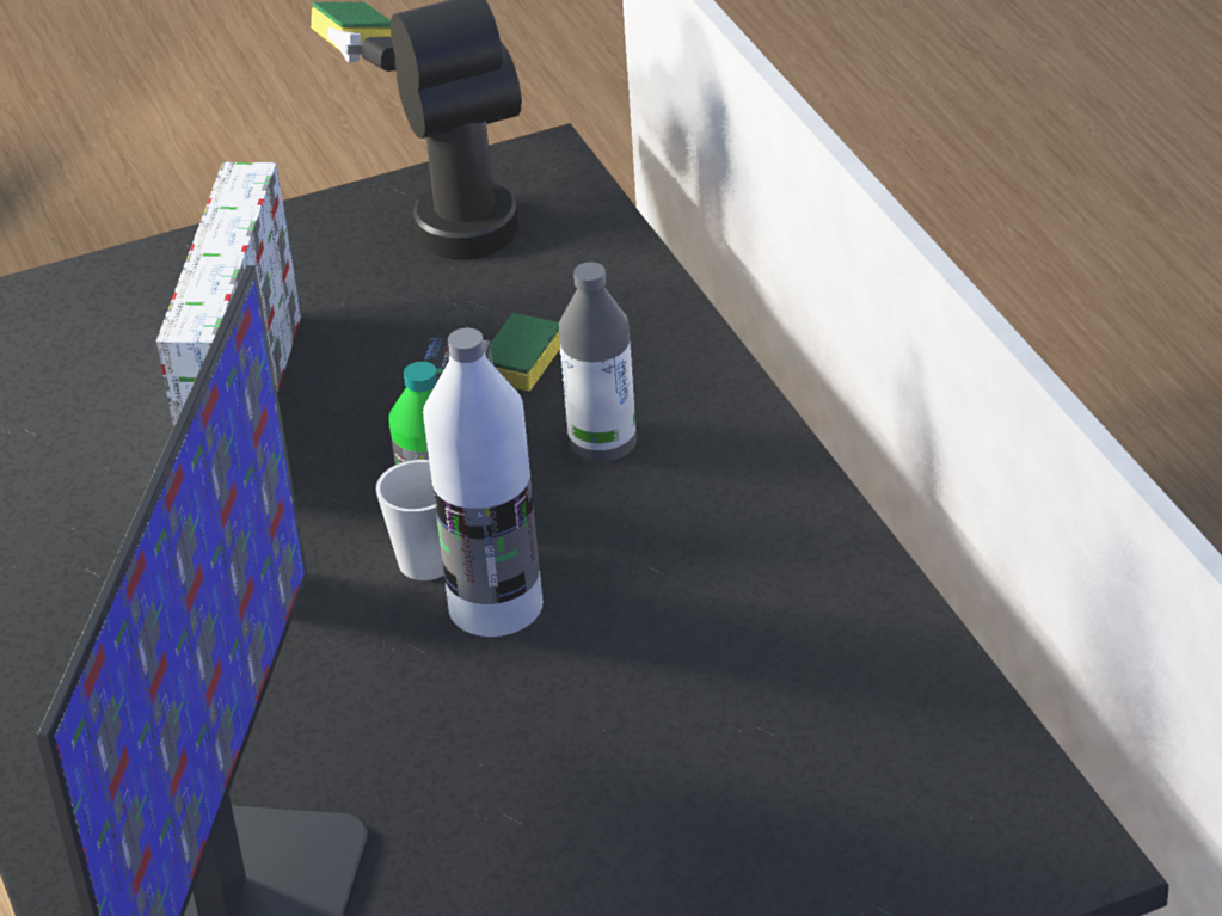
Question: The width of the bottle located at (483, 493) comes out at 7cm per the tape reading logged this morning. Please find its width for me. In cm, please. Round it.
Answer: 7cm.

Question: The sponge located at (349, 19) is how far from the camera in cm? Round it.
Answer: About 276cm.

